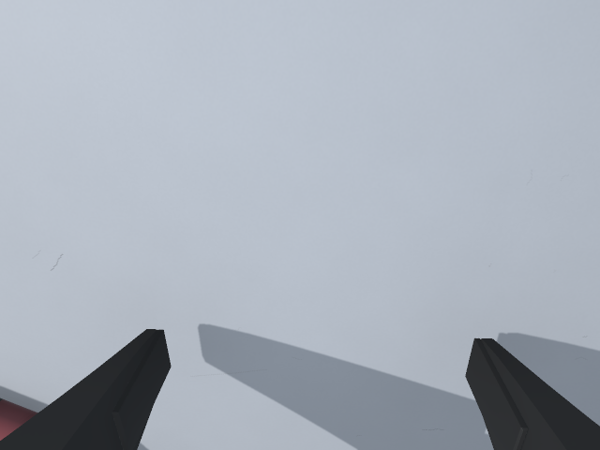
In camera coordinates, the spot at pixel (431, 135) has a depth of 99 millimetres.
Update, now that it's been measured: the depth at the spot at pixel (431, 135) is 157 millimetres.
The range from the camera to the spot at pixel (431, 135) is 157 millimetres.
